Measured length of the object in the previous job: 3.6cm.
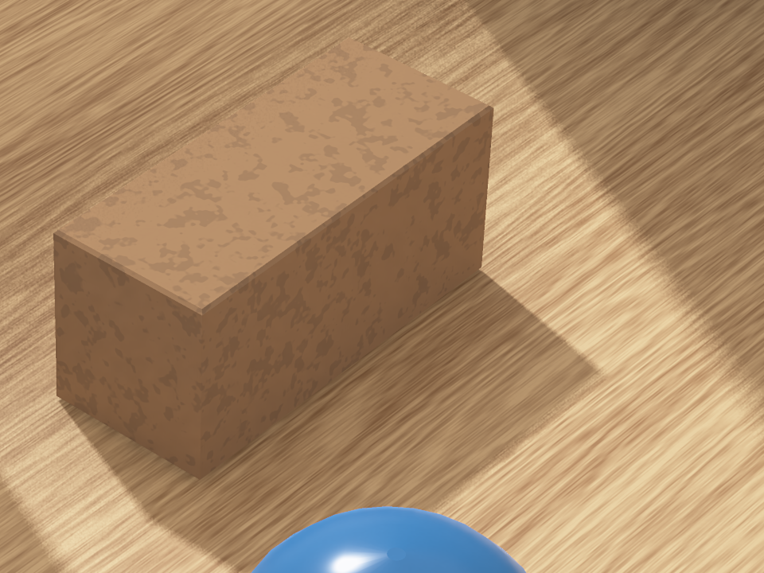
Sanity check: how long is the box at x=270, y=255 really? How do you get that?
Distance ≈ 76.2 cm
Edges: (67, 401), (470, 97)
Span in pixels = √((470 - 67)² + (401 - 97)²) = 505 px
Focal length ≈ 3450 px
Physical span = distance × span in pixels / focal length = 76.2 × 505 / 3450 = 11.2 cm
